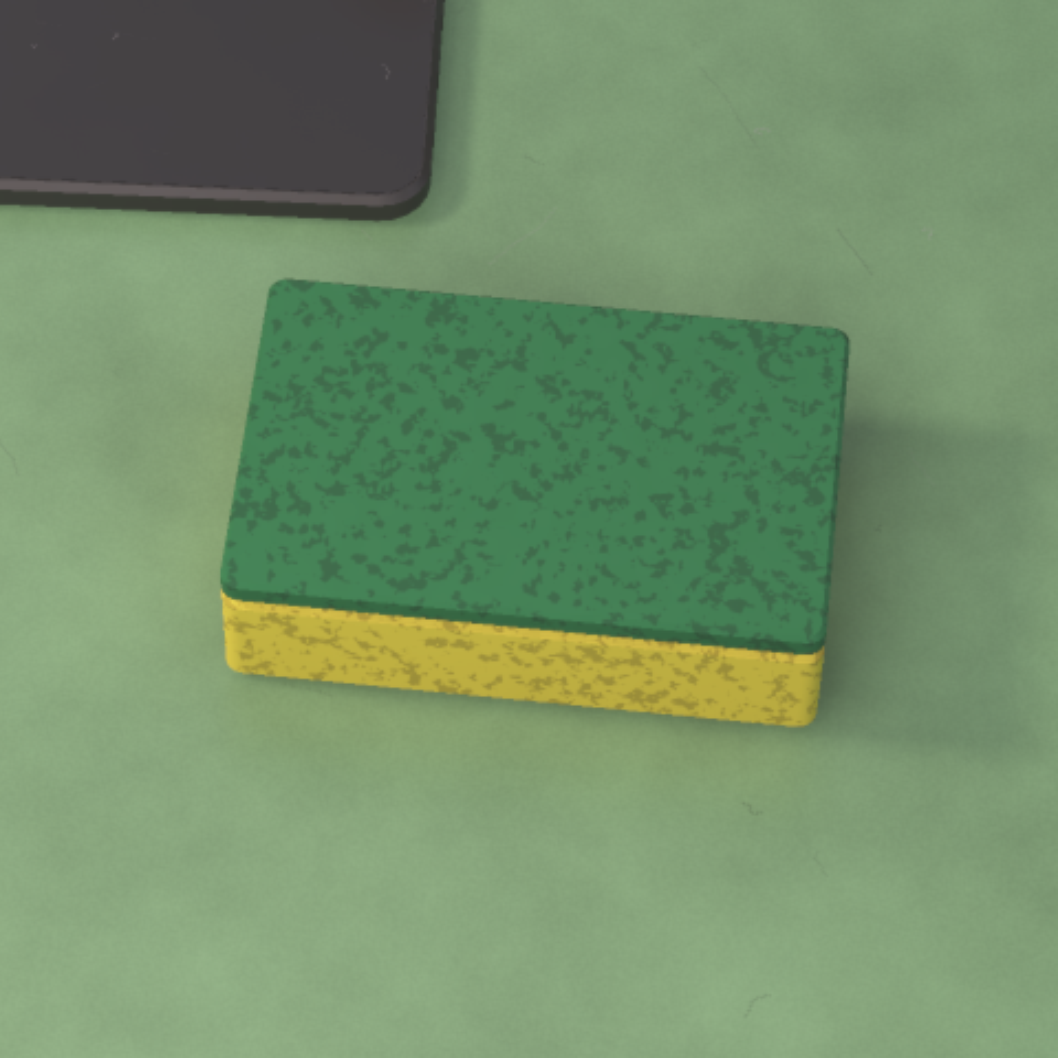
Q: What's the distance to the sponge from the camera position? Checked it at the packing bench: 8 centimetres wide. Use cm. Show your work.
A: Actual size ≈ 8.0 cm (your figure)
Endpoints: (514, 697), (552, 302)
Size in the image = √((552 − 514)² + (697 − 302)²) = 397 px
Focal length ≈ 4600 px
Distance = focal length × actual size / size in the image = 4600 × 8.0 / 397 = 92.7 cm
